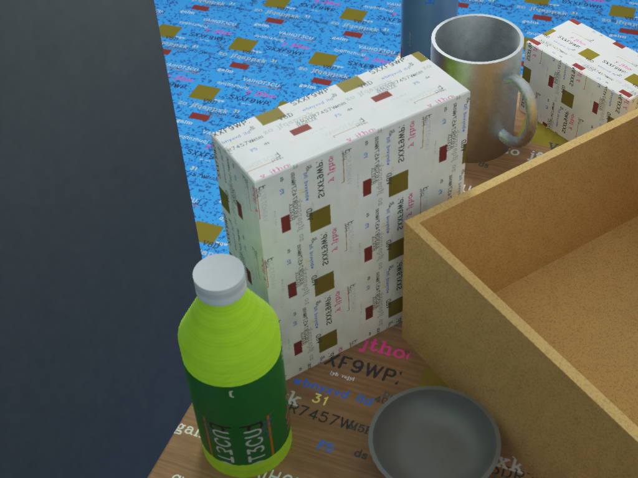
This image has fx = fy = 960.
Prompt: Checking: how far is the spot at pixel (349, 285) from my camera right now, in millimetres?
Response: 680

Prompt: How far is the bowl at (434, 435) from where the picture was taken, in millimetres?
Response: 662

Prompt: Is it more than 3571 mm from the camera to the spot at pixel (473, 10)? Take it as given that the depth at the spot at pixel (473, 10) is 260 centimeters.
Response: No.

